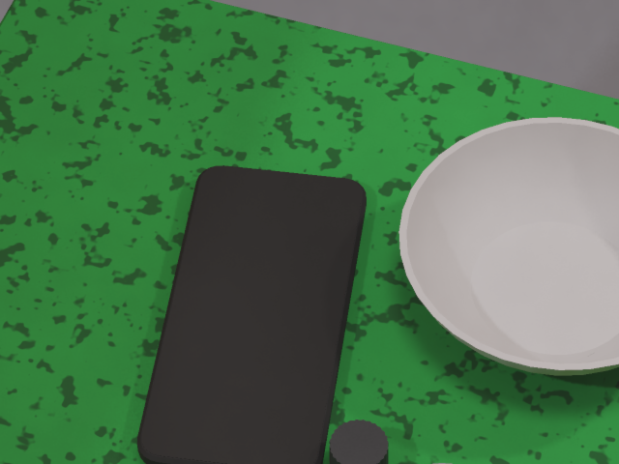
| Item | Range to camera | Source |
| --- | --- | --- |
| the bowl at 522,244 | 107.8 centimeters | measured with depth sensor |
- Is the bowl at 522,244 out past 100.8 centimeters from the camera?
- yes
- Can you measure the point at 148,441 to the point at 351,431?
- I get 9 centimeters.
